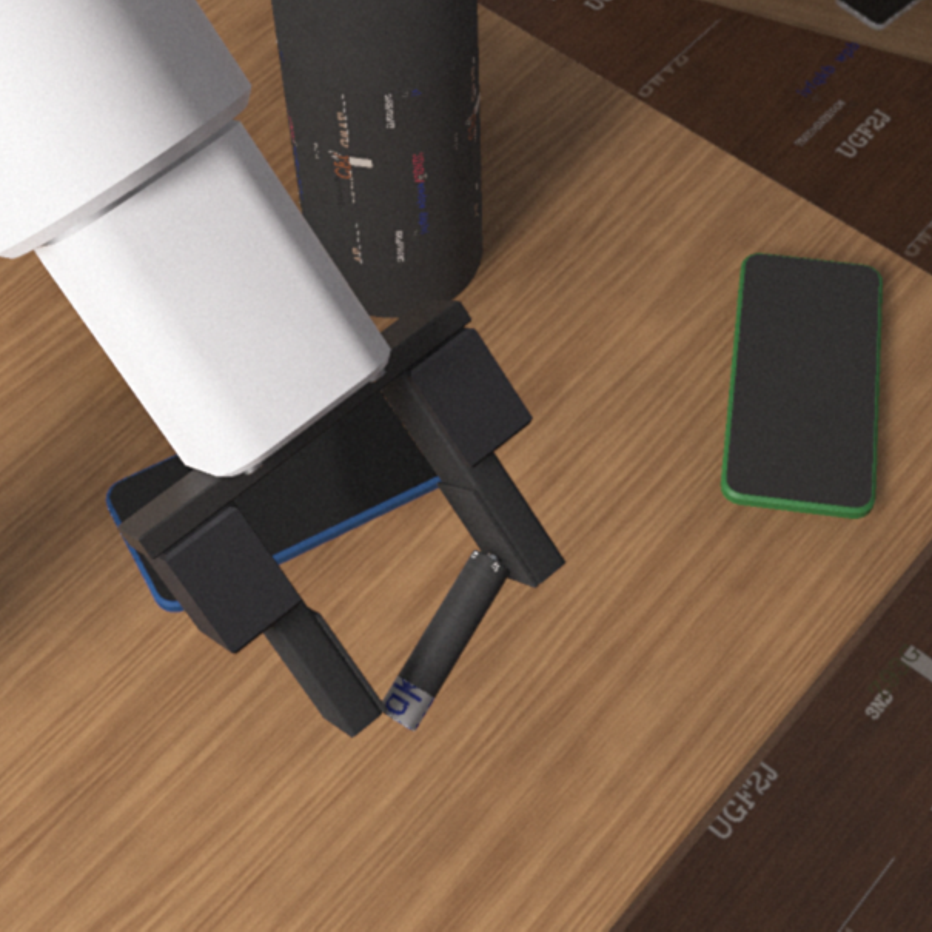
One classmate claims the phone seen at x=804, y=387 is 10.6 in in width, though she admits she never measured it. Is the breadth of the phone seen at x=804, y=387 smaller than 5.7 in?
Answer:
Yes.
